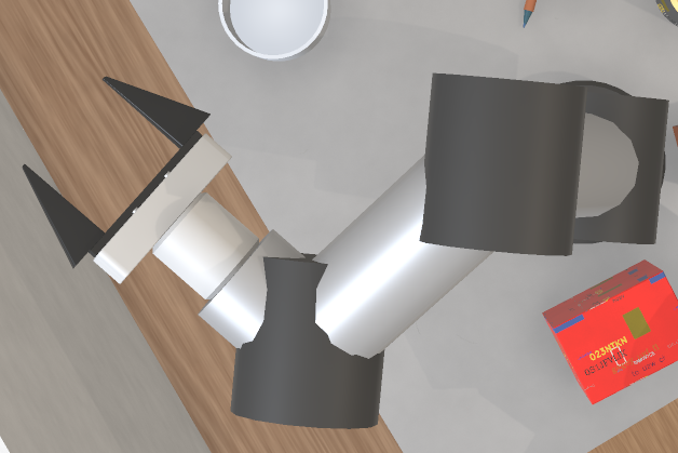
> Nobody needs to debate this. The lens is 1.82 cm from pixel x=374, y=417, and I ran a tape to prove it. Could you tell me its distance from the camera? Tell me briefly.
1.82 cm can't be right. It looks like about 1.82 m.
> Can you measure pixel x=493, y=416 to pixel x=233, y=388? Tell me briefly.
roughly 0.42 m
